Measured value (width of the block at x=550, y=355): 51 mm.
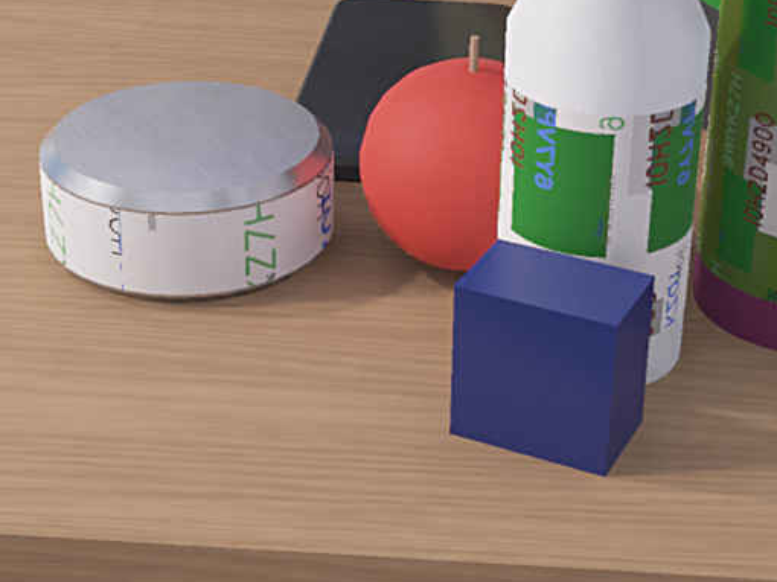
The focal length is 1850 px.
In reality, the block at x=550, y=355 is 51 mm wide.
